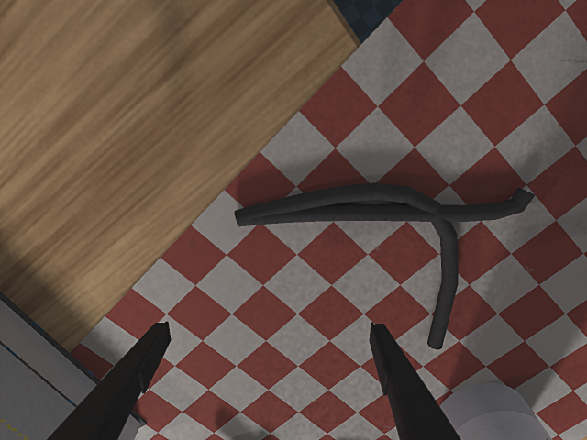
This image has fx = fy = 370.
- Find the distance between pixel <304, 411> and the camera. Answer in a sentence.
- The depth is 17.3 cm.
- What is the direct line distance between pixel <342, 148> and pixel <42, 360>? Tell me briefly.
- 15 cm
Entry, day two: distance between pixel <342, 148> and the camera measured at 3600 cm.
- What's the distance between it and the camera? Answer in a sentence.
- Roughly 12.9 cm. The 3600 cm figure must have the wrong number or unit.
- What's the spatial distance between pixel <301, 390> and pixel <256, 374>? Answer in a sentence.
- I'd say 2.2 cm.
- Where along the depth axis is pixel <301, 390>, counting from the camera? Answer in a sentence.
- The depth is 16.9 cm.
